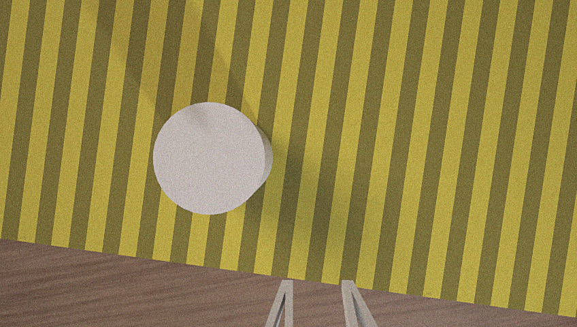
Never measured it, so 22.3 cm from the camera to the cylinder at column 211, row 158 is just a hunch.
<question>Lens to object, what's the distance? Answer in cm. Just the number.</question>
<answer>18.8</answer>
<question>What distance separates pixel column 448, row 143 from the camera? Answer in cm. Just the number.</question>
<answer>27</answer>
